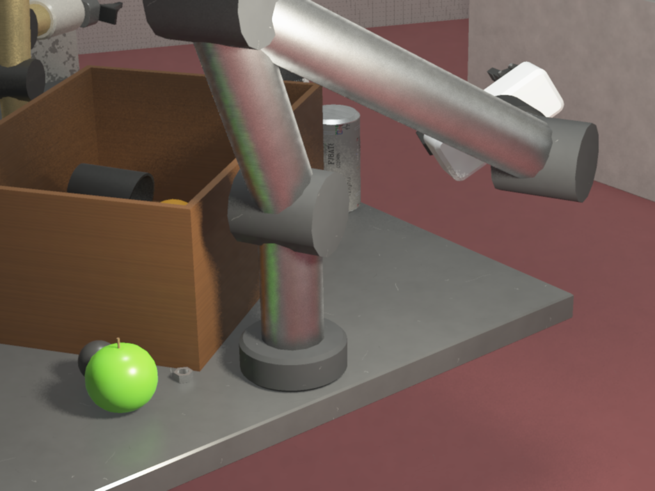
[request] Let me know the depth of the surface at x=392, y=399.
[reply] The depth is 8.8 ft.
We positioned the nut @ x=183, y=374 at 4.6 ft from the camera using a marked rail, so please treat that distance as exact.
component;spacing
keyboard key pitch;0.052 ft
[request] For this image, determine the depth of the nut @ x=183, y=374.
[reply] It's 4.6 ft.
